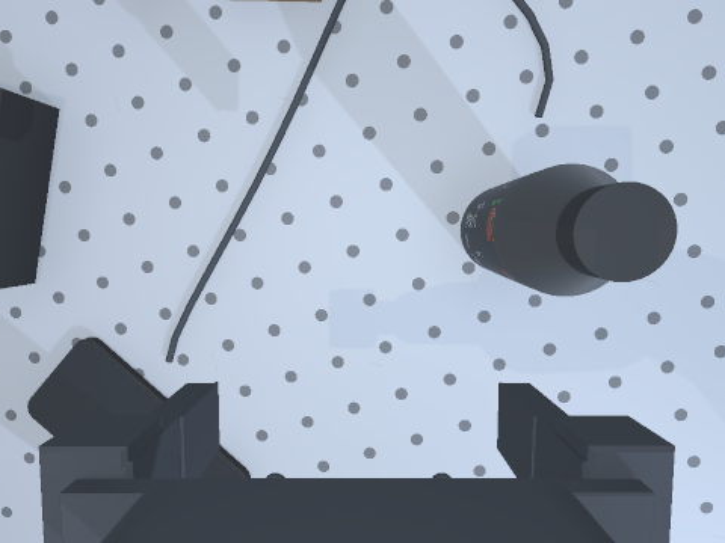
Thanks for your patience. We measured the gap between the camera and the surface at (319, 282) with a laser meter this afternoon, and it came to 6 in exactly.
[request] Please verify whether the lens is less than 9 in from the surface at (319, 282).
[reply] yes
